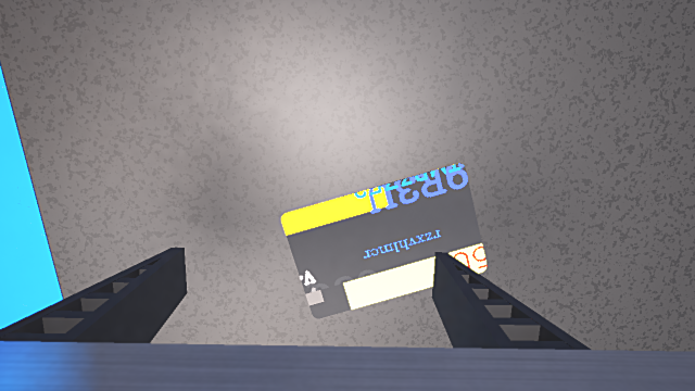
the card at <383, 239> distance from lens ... 7.7 in
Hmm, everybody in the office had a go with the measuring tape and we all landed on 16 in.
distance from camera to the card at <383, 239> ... 16 in
